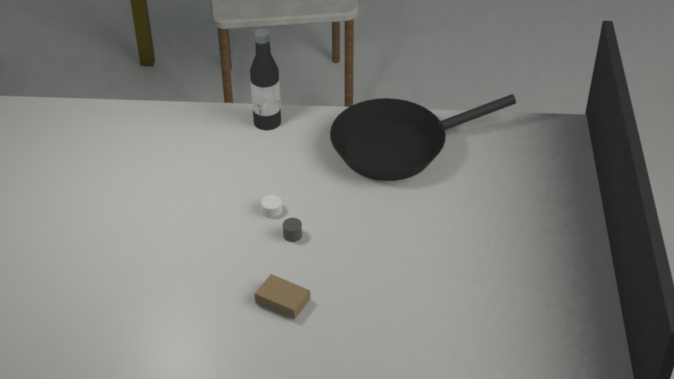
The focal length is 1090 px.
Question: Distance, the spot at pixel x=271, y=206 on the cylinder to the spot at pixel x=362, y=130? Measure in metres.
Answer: approx. 0.32 m

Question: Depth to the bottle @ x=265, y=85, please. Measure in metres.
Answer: approx. 2.25 m

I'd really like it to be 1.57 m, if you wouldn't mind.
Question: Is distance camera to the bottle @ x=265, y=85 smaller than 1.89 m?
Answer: no

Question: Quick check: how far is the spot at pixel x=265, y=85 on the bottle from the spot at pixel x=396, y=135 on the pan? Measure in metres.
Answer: approx. 0.3 m

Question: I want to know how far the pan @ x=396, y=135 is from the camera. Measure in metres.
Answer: approx. 2.31 m

